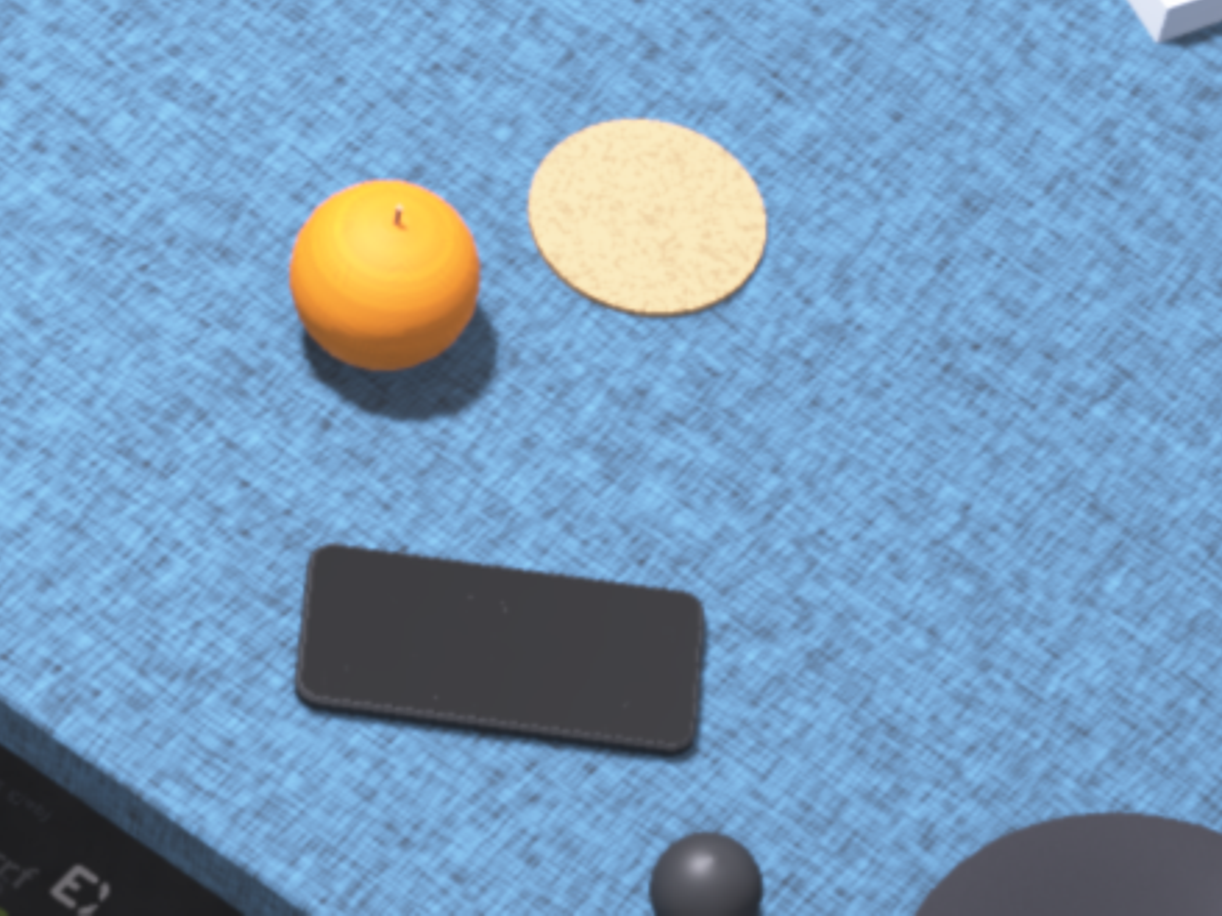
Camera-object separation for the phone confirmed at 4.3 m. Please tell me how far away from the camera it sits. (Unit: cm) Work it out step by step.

Distance = 430.0 cm, as given
There's nothing to calculate: the depth is 430.0 cm.
